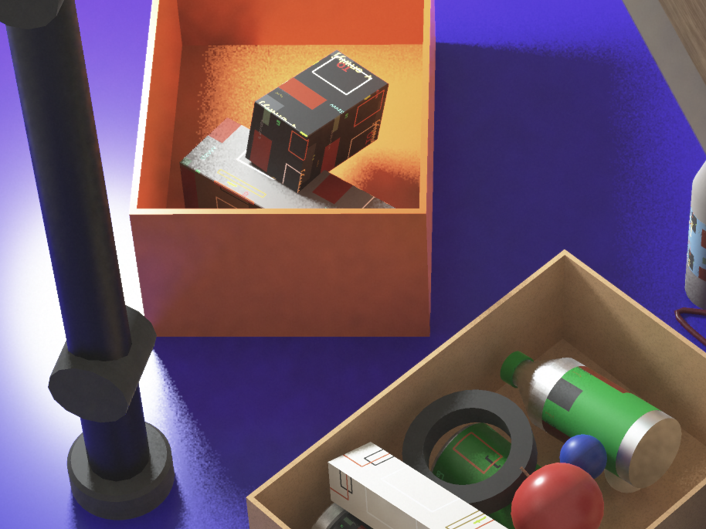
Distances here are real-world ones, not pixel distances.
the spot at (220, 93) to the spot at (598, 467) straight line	2.1 feet
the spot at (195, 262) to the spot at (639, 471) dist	1.5 feet
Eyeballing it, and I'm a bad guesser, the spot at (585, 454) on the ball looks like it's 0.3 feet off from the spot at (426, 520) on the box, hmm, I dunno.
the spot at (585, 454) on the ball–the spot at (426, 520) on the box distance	0.5 feet
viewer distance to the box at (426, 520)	7.6 feet
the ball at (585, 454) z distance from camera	7.9 feet
